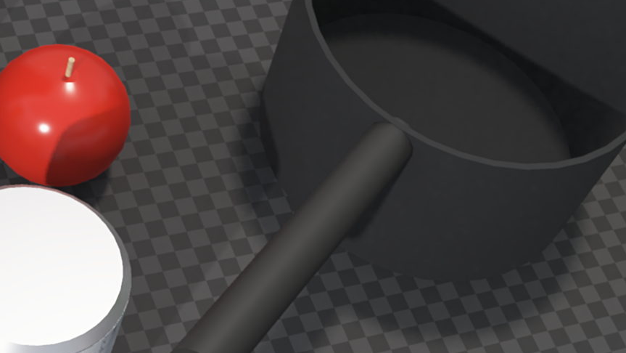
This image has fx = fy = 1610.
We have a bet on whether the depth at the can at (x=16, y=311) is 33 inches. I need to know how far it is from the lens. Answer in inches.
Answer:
Approx. 22 inches.
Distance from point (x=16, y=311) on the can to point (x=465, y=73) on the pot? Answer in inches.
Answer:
Approx. 13 inches.
